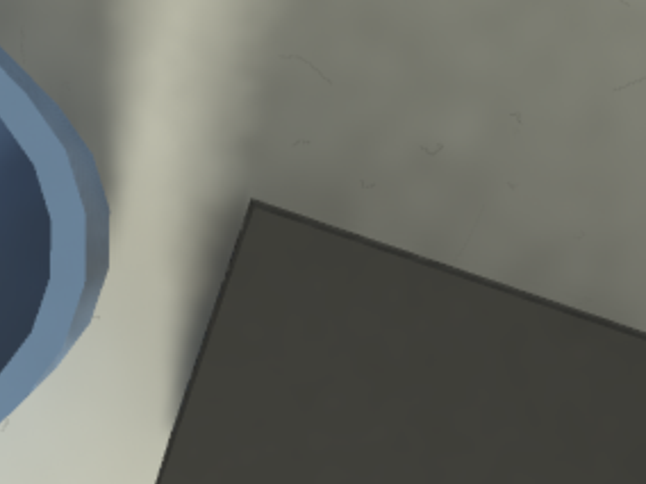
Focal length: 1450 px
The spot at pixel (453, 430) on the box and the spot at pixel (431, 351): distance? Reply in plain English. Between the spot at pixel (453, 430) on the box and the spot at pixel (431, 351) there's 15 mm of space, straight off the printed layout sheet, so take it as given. The spot at pixel (453, 430) on the box and the spot at pixel (431, 351) are 15 mm apart.
